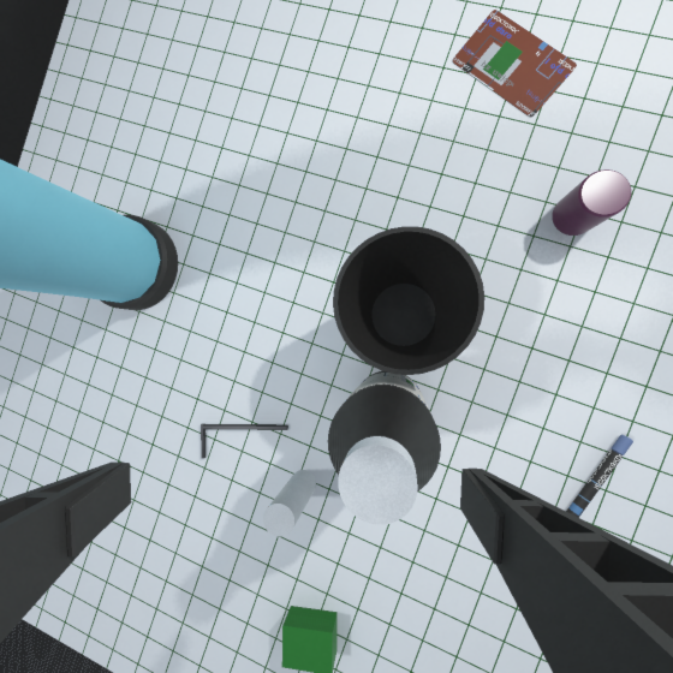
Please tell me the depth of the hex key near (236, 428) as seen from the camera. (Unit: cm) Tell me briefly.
About 33.4 centimetres.
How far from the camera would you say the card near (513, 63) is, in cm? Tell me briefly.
I'd estimate 30.3 centimetres.
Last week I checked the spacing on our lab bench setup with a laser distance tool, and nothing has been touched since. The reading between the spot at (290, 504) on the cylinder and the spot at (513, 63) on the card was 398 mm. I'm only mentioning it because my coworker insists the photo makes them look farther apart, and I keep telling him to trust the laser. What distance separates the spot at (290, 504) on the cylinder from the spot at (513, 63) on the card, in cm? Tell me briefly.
I get 39.8 centimetres.
